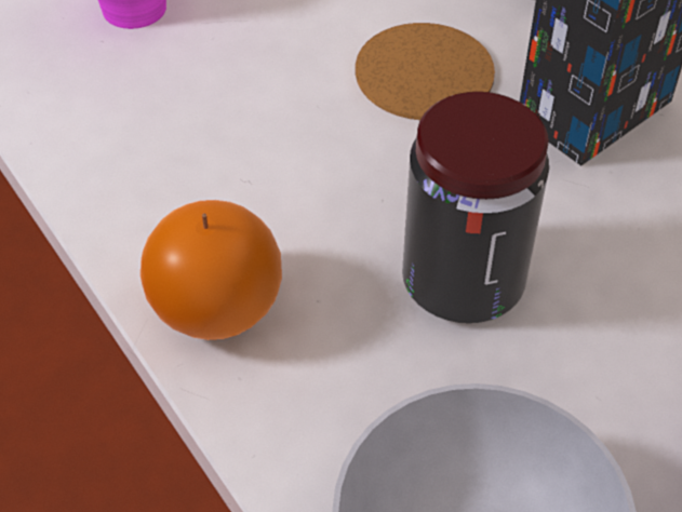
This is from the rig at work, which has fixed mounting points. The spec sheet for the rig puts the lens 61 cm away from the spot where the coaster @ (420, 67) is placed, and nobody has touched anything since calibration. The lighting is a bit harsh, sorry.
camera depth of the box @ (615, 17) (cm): 49.5
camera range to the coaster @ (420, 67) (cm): 61
